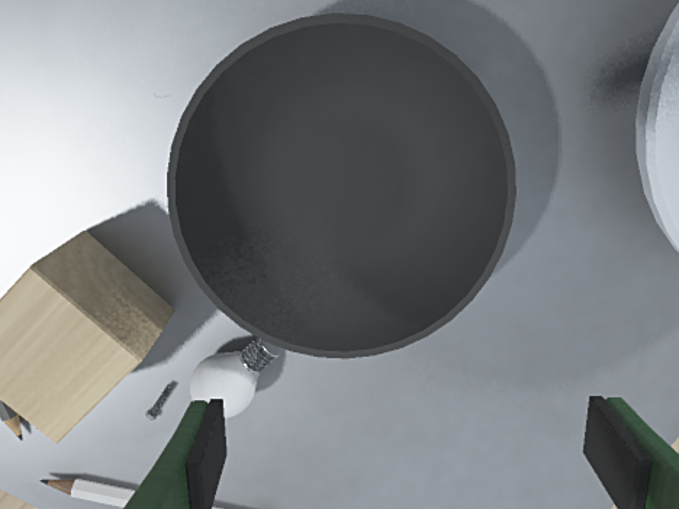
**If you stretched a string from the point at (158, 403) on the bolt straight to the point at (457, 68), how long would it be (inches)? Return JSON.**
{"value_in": 7.4}

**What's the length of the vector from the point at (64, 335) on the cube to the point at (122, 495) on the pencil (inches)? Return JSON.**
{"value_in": 4.3}

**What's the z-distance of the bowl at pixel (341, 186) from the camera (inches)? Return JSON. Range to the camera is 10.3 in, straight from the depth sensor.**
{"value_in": 10.3}

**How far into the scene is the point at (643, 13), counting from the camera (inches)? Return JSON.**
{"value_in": 9.7}

